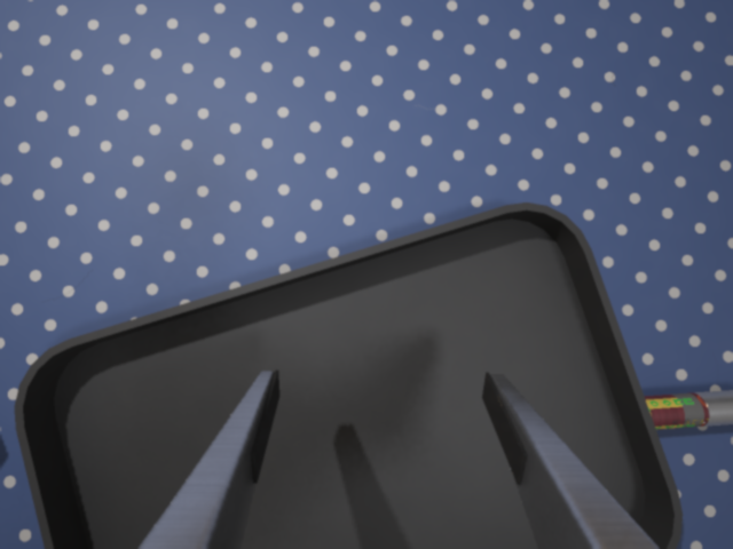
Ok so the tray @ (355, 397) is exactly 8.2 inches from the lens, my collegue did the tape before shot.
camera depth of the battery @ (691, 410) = 7.8 inches
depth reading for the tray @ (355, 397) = 8.2 inches
